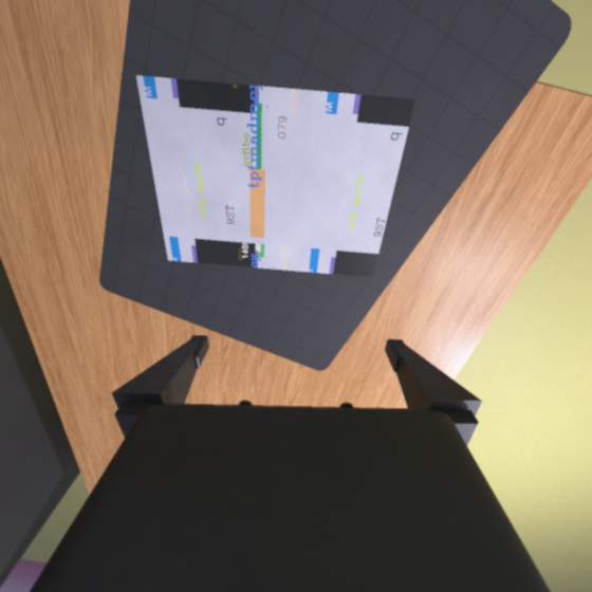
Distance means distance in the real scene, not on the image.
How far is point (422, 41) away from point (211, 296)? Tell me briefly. Roughly 39cm in a straight line.
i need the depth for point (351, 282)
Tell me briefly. About 40cm.
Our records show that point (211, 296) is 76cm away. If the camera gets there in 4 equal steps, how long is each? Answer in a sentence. That would be 19cm.
